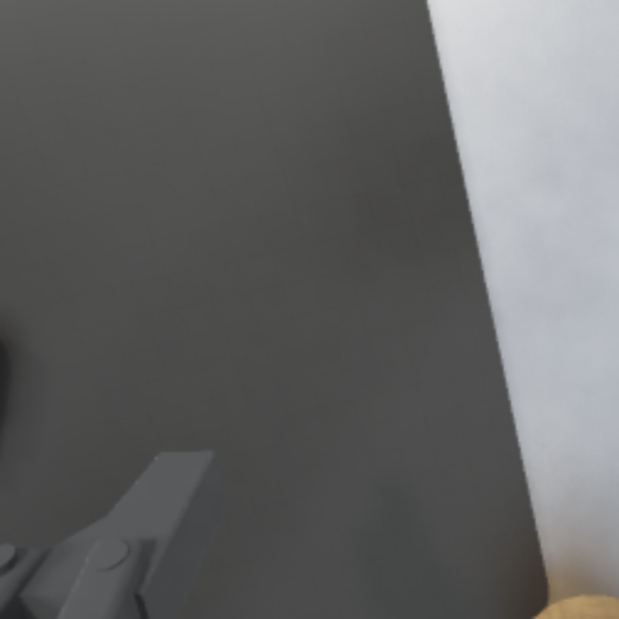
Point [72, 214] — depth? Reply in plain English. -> Looks like 20.6 centimeters.
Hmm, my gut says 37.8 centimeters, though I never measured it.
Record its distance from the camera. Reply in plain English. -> That's 20.6 centimeters.
